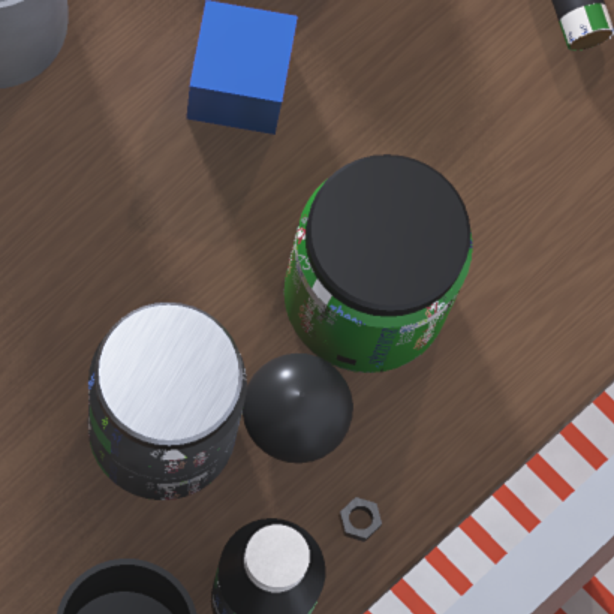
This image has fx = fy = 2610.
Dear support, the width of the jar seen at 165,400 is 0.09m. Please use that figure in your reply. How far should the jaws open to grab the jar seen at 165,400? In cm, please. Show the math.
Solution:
Physical size ≈ 9.0 cm, as given
No estimate is needed, so the answer is 9.0 cm.
